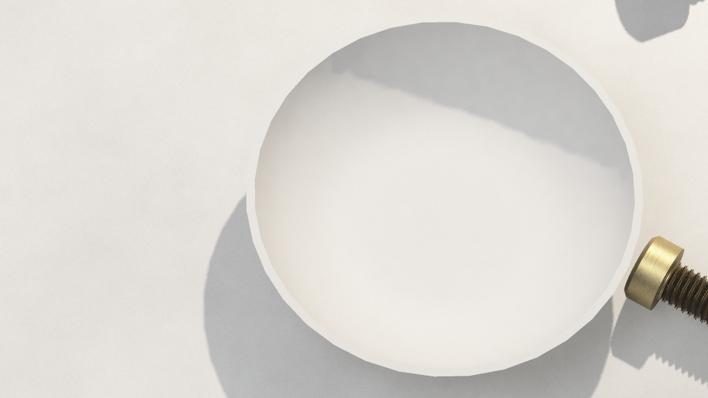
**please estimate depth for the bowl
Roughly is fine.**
47 inches

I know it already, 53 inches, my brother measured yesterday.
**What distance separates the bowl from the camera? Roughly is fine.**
53 inches

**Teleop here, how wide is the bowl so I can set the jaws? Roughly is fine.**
6 inches

